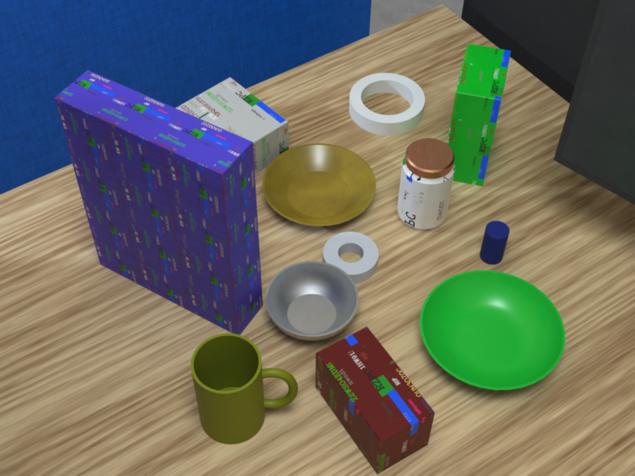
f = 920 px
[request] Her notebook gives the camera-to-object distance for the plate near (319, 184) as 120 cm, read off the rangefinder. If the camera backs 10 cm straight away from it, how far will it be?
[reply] 130 cm
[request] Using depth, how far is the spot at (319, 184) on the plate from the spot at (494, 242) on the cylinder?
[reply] Roughly 24.7 cm
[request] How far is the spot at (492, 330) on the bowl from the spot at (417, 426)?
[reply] Roughly 19.3 cm
